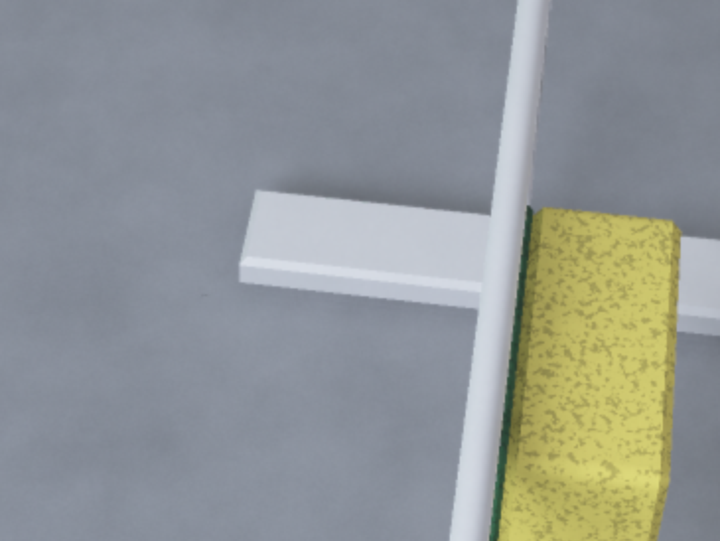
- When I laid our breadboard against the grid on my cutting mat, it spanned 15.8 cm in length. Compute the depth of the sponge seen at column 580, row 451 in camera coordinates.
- Around 40.2 cm.
